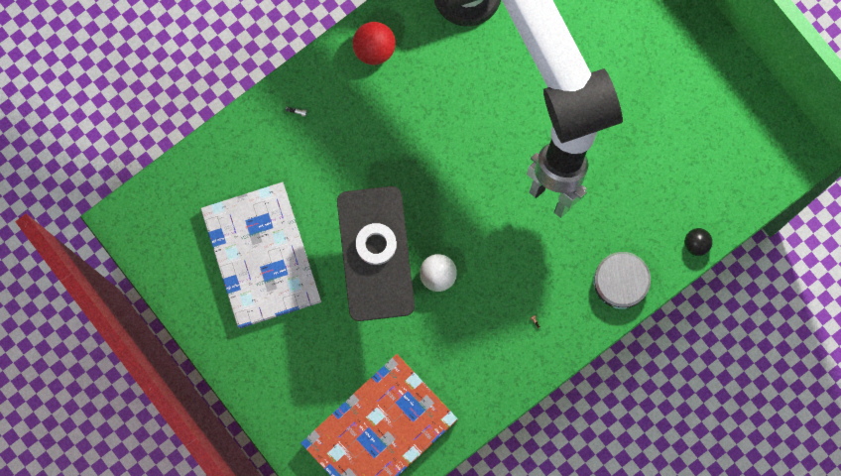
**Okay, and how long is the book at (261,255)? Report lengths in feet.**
0.6

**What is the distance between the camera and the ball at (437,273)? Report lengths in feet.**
10.2

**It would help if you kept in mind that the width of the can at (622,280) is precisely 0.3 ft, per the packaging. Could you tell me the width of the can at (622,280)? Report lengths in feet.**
0.3

